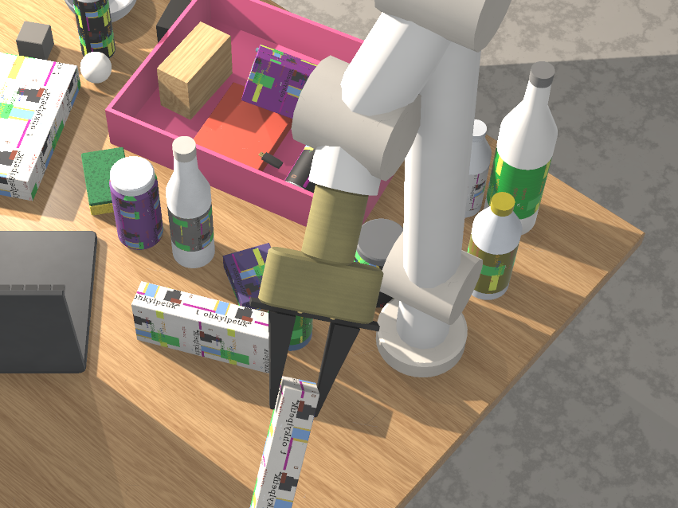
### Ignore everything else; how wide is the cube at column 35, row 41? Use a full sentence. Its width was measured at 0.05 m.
In reality, the cube at column 35, row 41 is 0.05 m wide.

